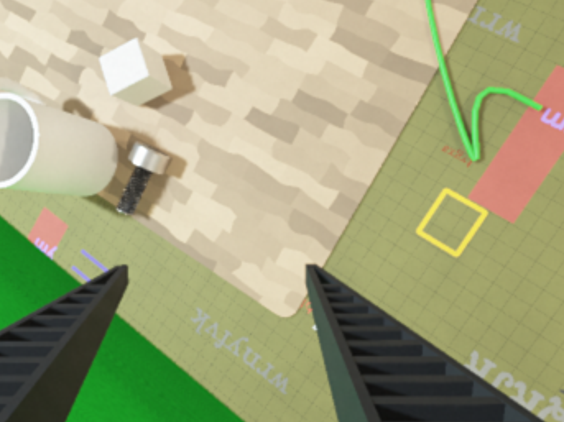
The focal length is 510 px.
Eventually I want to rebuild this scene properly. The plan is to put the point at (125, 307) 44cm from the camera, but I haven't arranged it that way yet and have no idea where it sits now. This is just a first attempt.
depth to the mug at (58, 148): 35cm
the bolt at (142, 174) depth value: 39cm
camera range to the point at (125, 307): 42cm
